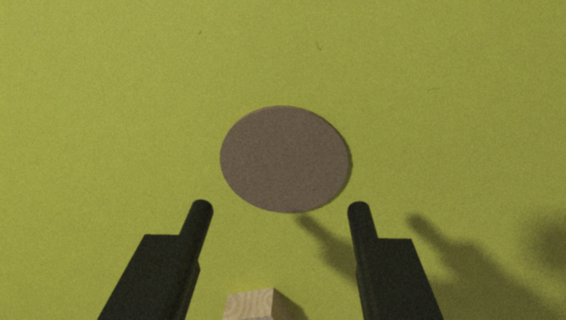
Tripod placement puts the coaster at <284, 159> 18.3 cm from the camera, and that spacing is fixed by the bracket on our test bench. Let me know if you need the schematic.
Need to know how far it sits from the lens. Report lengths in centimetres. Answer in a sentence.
The camera is 18.3 cm from the coaster at <284, 159>.
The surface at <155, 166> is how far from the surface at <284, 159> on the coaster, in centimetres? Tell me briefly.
Straight line: 8.4 cm.
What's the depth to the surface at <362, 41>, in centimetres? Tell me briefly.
14.6 cm.
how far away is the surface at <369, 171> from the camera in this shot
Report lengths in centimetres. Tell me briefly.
18.9 cm from the camera.
